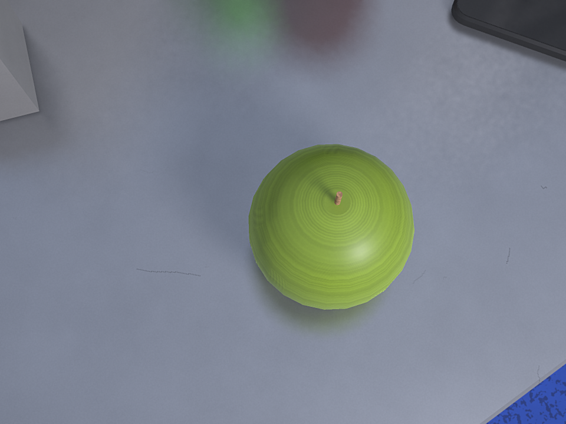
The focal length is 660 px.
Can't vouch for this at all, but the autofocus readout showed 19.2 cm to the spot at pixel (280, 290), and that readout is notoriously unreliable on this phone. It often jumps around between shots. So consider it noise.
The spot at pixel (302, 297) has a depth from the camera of 29.4 cm.
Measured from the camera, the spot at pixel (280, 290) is 30.3 cm away.
